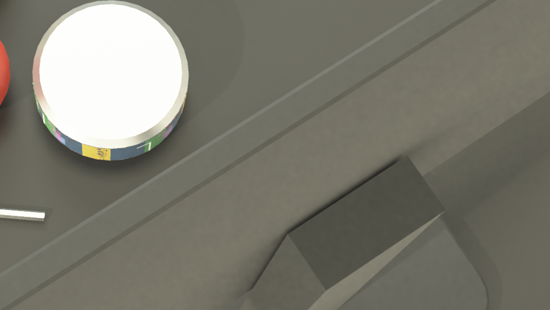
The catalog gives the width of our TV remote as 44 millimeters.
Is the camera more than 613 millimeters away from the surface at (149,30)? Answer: Yes
